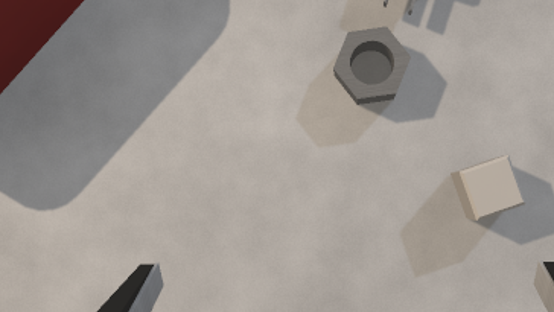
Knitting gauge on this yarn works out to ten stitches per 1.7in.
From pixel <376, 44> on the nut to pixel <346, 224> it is 3.5in.
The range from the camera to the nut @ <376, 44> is 9.4in.
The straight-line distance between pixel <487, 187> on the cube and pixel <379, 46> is 3.3in.
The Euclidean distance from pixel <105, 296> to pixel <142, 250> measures 1.2in.
